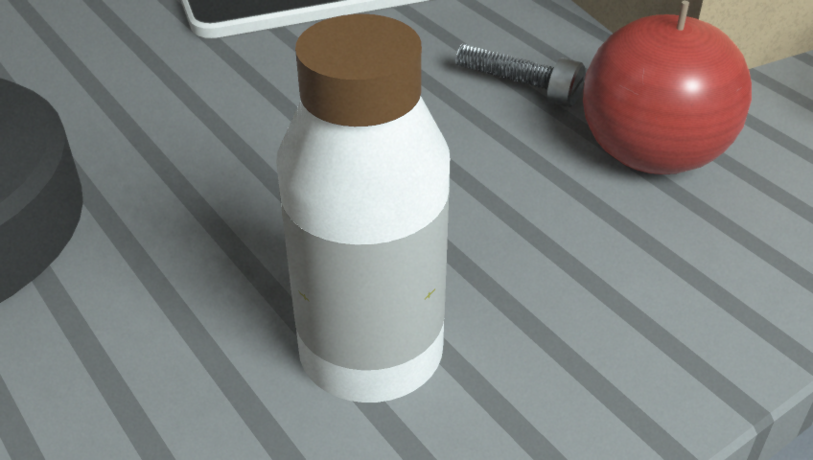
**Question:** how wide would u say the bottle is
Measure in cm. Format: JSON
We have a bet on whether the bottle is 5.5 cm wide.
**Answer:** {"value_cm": 4.3}

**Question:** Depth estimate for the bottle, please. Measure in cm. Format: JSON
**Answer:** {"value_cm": 22.9}

